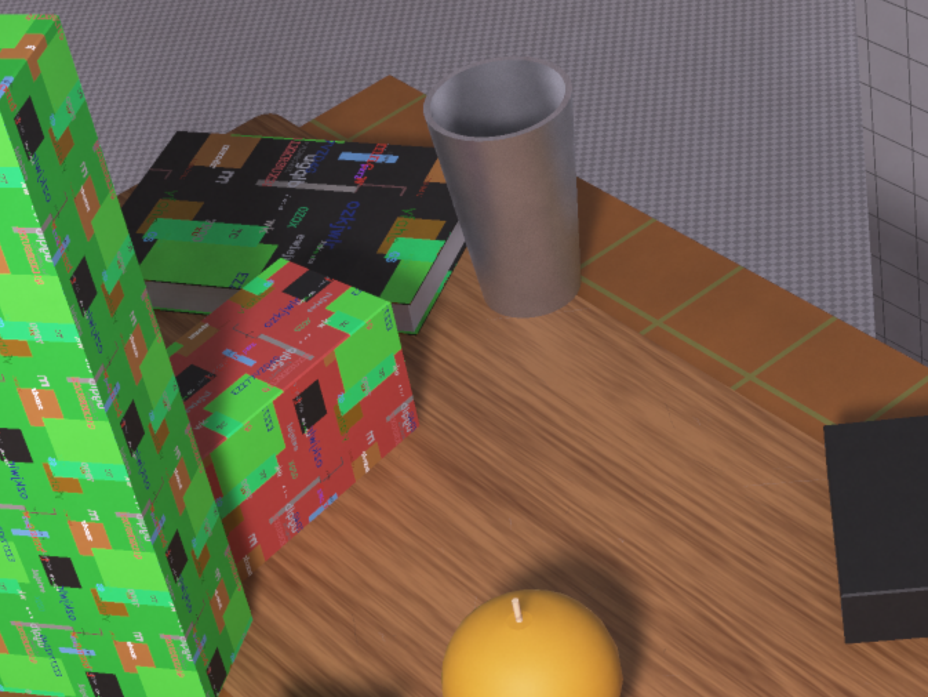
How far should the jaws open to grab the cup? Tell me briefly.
Maybe 2.2 in.
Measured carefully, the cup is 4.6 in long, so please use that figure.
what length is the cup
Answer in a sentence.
It's 4.6 in.
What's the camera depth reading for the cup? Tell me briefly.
Depth: 40.6 in.
